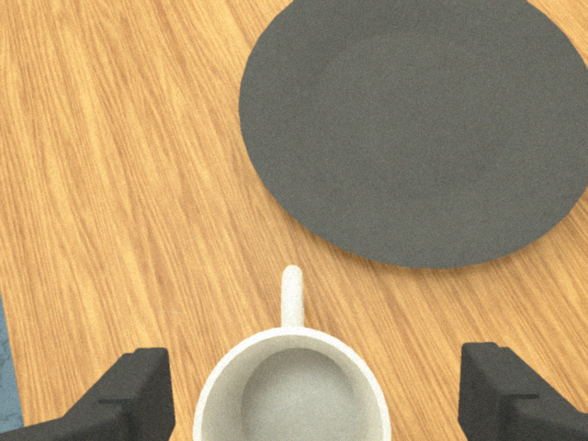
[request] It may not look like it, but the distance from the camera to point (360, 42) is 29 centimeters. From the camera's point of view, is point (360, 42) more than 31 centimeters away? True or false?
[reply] false
